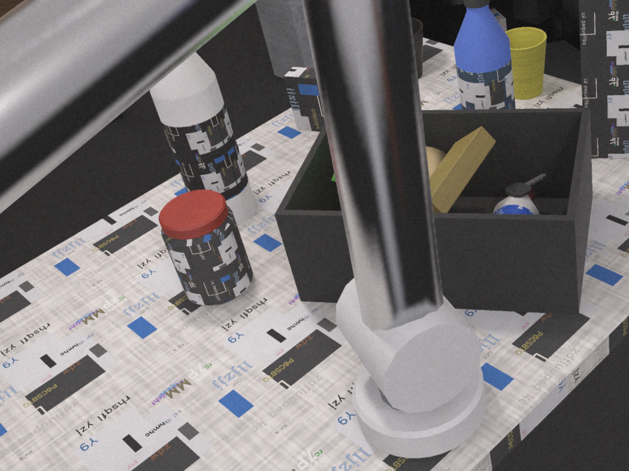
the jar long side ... 12.7cm
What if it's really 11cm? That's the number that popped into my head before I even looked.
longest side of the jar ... 12.7cm
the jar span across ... 7.6cm
